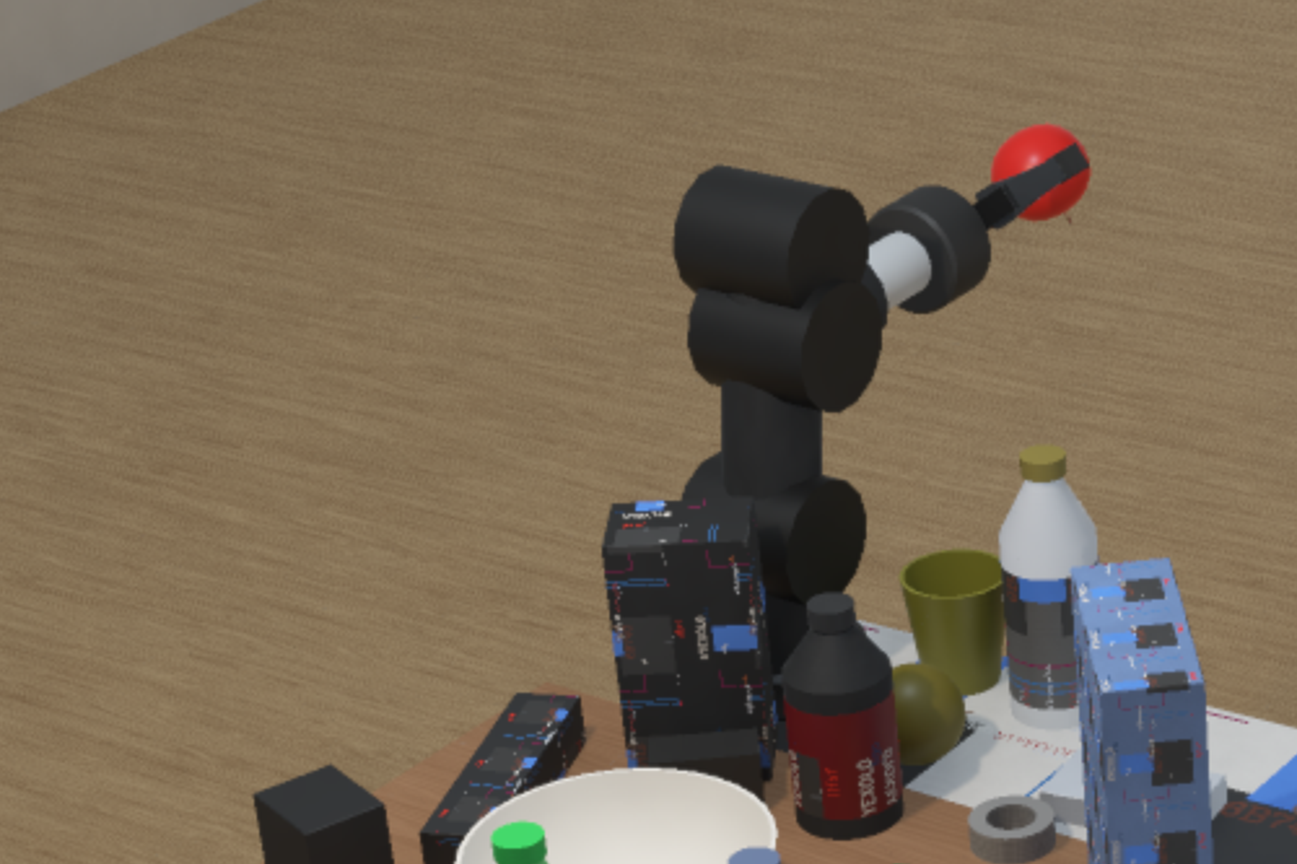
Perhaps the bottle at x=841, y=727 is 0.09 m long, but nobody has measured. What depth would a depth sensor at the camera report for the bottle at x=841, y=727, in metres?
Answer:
About 2.53 m.
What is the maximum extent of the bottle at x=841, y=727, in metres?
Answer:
About 0.16 m.
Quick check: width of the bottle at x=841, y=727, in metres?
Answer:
About 0.07 m.
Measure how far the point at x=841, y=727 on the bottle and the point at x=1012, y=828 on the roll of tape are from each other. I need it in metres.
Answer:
About 0.13 m.
